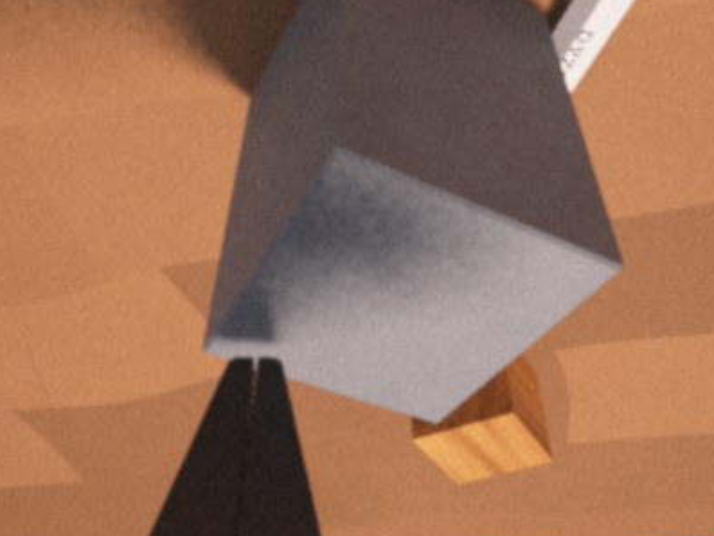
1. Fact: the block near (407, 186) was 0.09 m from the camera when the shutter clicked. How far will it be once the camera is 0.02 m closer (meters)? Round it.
0.07 m
